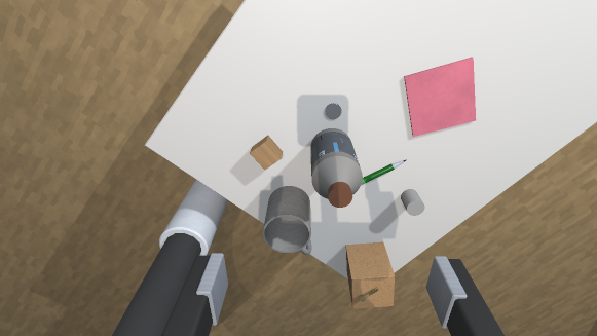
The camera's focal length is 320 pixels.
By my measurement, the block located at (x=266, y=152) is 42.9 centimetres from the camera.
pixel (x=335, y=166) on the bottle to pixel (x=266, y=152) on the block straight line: 11.8 centimetres
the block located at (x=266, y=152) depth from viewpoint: 42.9 centimetres
